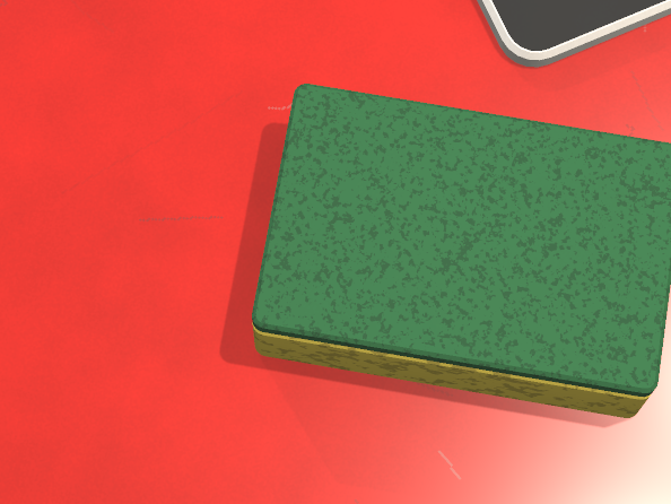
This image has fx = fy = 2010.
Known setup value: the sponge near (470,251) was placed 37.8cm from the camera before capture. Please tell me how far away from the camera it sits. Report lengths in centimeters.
37.8cm
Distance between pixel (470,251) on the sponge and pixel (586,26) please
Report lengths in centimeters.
6.2cm
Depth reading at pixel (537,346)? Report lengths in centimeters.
37.3cm
